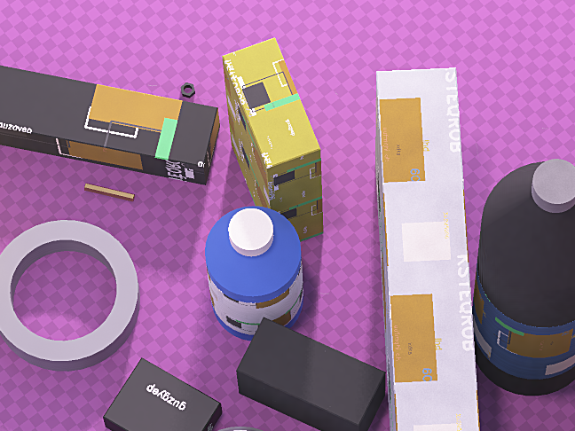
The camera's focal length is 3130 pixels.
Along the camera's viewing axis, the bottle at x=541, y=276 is 6.5 ft out.
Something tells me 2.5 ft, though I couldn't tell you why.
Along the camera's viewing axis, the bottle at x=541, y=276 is 6.5 ft out.
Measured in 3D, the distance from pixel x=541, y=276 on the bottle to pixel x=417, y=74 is 0.6 ft.
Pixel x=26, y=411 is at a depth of 7.3 ft.
